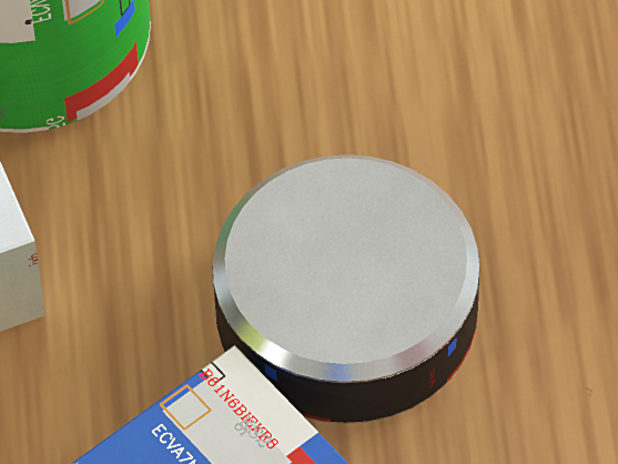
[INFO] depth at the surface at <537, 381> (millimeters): 1184
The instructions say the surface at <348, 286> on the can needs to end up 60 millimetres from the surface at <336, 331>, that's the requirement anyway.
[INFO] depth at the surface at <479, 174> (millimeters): 1227
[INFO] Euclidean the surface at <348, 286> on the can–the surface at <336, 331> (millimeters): 17
